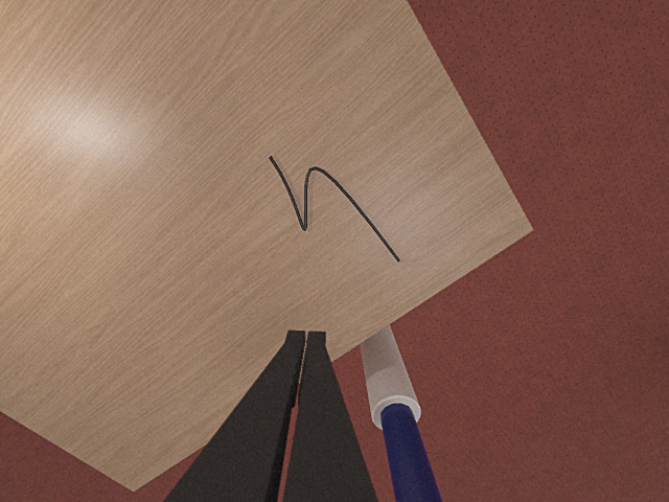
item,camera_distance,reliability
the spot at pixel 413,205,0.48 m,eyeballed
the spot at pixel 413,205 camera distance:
0.36 m
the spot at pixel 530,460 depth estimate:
1.75 m
